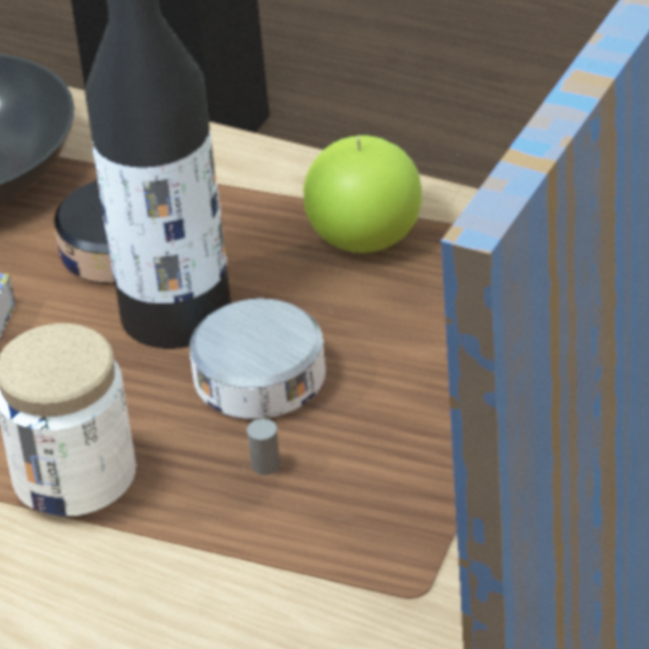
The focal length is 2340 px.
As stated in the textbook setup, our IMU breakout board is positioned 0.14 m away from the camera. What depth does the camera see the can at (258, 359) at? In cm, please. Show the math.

Physical span ≈ 8.3 cm
Edge pixels: (191, 366), (323, 352)
Span in the image = √((323 − 191)² + (366 − 352)²) = 133 px
Distance = focal length × physical span ÷ span in the image = 2340 × 8.3 ÷ 133 = 146.0 cm
